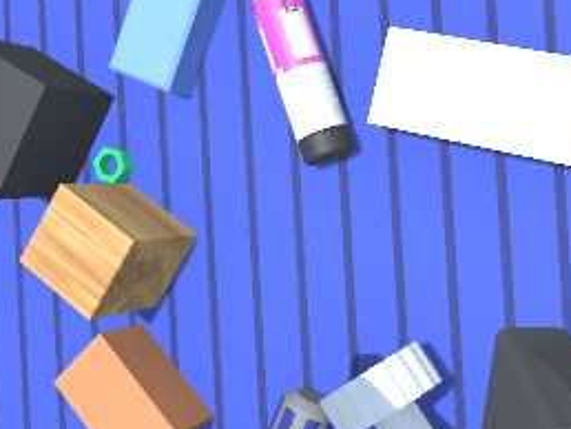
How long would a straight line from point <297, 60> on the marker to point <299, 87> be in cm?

around 0.9 cm

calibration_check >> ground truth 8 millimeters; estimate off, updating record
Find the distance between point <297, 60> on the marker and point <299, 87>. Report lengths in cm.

0.8 cm

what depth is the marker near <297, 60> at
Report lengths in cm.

around 28.7 cm

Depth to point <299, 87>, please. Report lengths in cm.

around 28.6 cm

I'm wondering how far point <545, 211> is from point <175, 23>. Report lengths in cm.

around 12.4 cm

